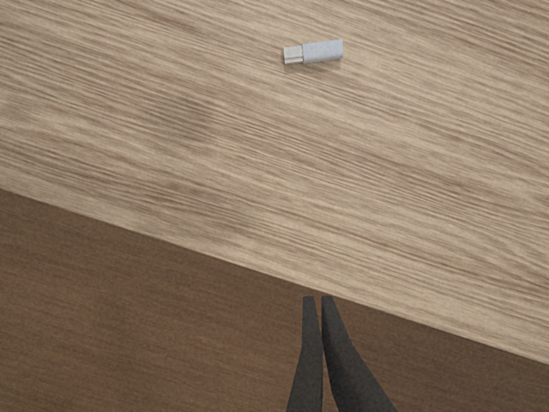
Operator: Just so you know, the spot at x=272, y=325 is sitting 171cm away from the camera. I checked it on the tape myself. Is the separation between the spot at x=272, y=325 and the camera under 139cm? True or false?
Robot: false
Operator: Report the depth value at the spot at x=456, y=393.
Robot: approx. 177.8cm
